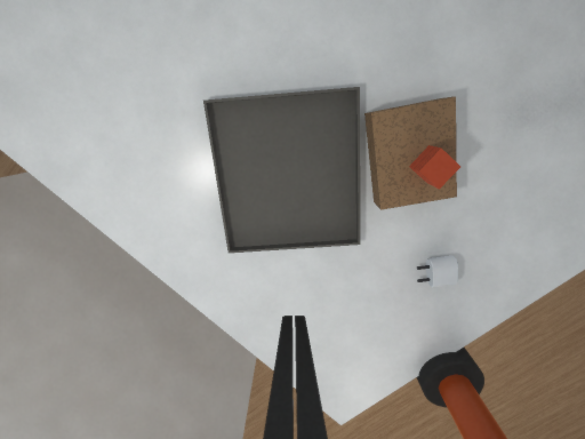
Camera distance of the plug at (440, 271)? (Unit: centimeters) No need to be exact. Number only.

37

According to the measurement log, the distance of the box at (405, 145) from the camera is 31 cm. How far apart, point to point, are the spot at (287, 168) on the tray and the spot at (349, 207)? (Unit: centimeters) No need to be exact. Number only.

9

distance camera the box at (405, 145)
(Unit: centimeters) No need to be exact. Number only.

31

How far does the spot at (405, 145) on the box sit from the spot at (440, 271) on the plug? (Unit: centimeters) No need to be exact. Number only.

17

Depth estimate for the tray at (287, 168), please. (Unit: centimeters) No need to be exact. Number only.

35

